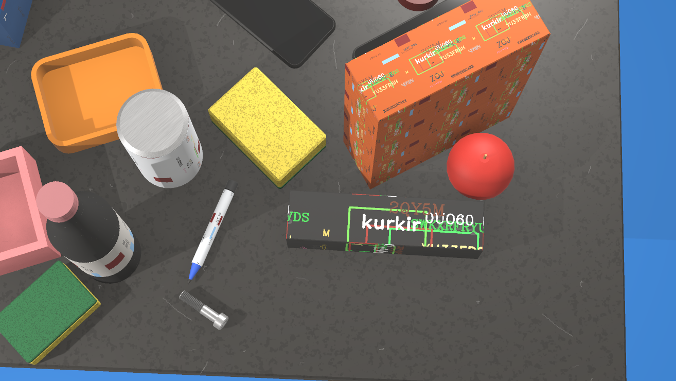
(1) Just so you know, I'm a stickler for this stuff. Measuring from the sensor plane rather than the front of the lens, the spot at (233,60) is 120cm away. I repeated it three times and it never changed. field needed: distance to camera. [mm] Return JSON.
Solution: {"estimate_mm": 1200}
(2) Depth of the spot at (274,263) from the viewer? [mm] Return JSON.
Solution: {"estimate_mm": 1147}
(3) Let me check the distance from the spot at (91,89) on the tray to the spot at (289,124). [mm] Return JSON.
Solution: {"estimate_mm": 218}
